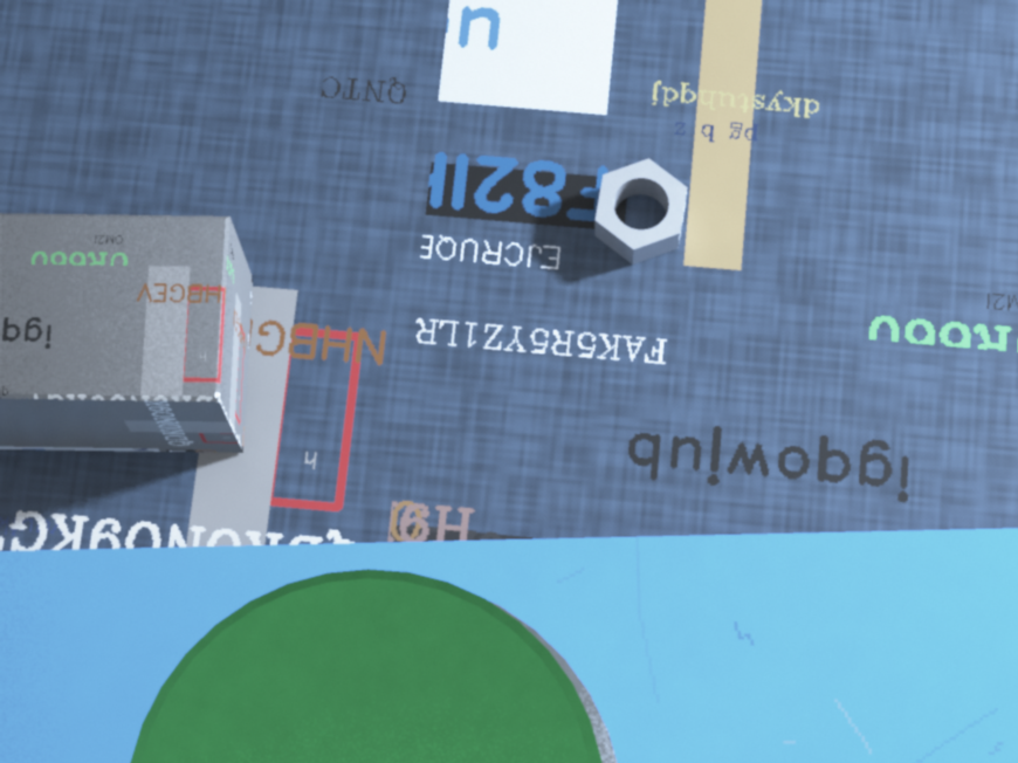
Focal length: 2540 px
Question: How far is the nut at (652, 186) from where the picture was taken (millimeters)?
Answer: 577mm

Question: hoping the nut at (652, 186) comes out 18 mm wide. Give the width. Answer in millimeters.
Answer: 19mm

